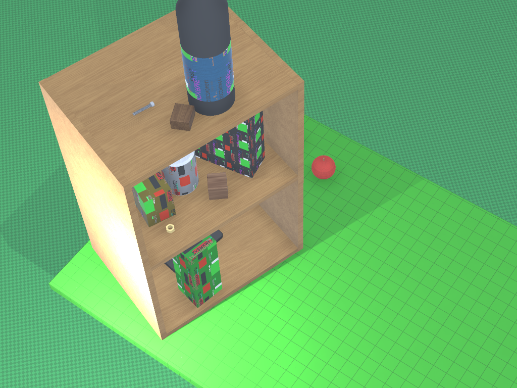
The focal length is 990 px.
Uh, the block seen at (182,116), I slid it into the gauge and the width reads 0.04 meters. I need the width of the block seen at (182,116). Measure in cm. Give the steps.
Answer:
True size = 4.0 cm, as given
So the width is 4.0 cm.
